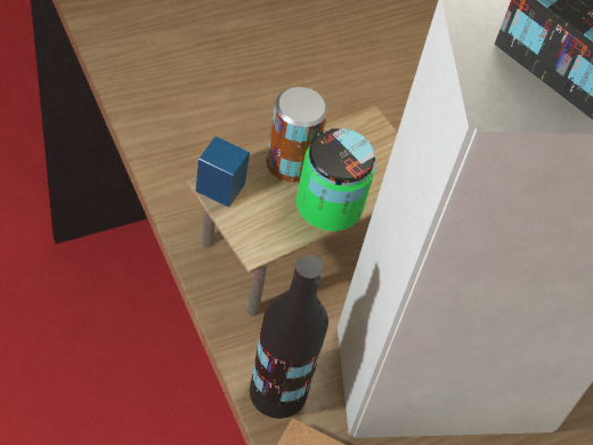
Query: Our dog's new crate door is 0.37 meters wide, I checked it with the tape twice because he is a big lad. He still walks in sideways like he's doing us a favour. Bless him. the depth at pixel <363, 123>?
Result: 1.515 meters
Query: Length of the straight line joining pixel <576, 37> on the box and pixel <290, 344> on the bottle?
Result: 0.522 meters
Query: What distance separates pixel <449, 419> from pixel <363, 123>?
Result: 0.423 meters
